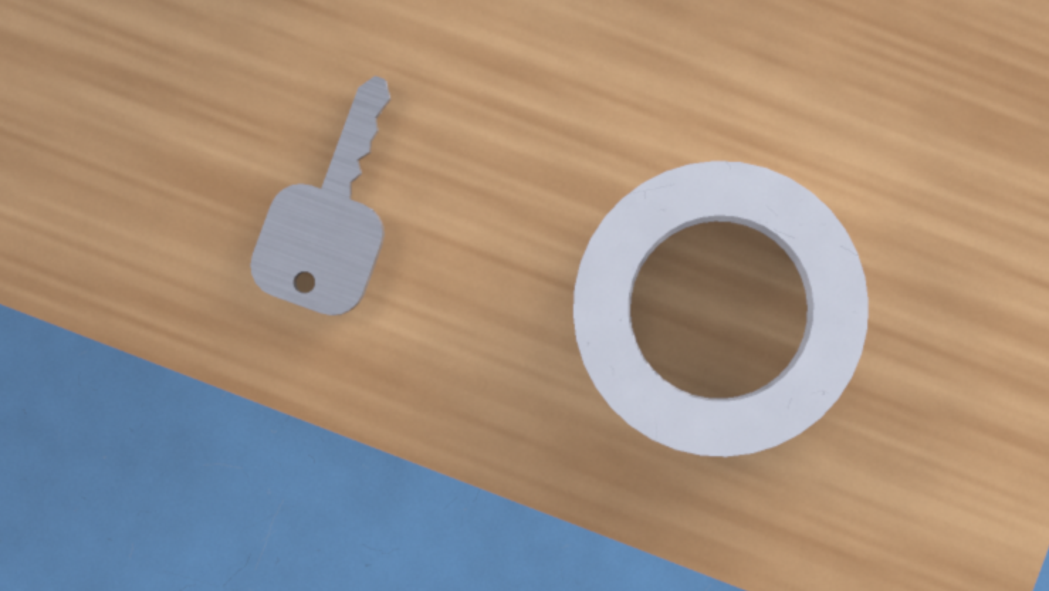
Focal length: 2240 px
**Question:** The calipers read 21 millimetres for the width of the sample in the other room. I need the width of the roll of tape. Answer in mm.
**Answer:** 50

